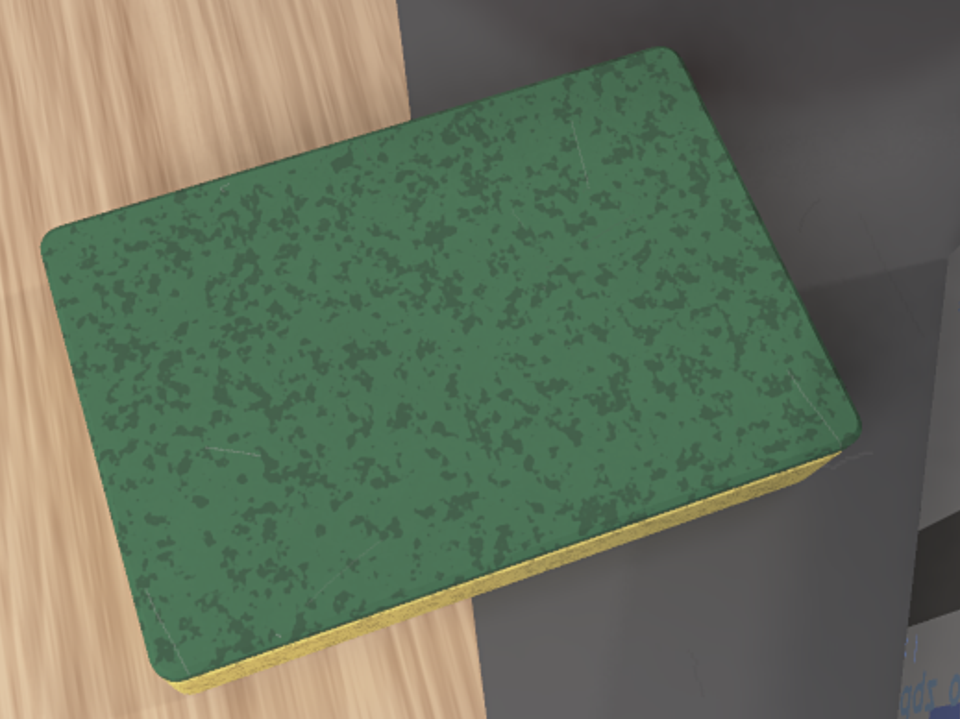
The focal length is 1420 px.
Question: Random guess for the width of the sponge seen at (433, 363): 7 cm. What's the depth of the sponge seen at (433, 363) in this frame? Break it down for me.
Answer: Real size: about 7.2 cm
Edge pixels: (363, 135), (519, 580)
Apparent size = sqrt((519 - 363)^2 + (580 - 135)^2) = 472 px
Depth = focal length * real size / apparent size = 1420 * 7.2 / 472 = 21.7 cm
